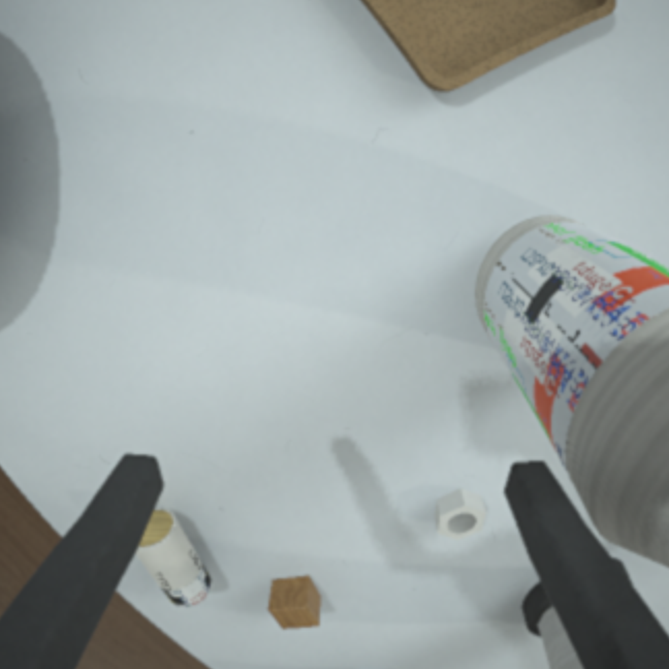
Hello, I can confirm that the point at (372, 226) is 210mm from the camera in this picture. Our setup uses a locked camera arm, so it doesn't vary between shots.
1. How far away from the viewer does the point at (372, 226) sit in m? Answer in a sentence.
The stated value is 0.21 meters.
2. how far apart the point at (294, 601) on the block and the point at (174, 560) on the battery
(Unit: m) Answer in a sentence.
It comes to 0.096 meters.
